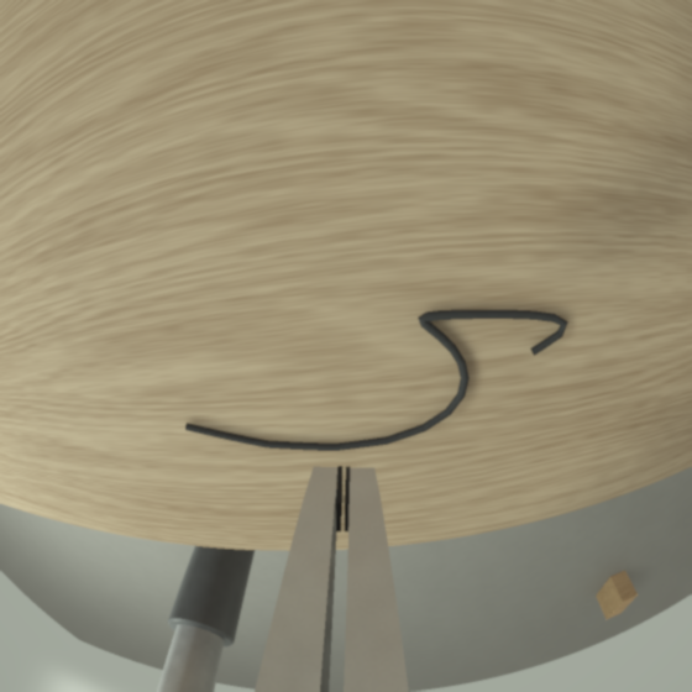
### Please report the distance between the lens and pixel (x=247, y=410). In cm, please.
20 cm

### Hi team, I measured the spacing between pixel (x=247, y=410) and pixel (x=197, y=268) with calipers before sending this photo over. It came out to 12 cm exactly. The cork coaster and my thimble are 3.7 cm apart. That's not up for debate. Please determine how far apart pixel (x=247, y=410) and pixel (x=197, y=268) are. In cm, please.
12 cm

